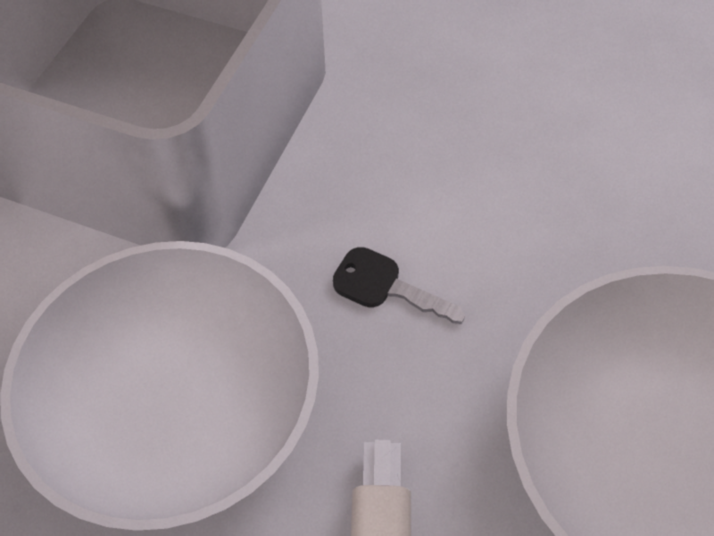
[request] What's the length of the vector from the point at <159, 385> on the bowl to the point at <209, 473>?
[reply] 37 mm.
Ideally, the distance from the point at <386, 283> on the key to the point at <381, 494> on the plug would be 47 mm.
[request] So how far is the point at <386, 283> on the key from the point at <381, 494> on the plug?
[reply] 81 mm.
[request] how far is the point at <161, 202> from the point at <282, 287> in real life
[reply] 51 mm.
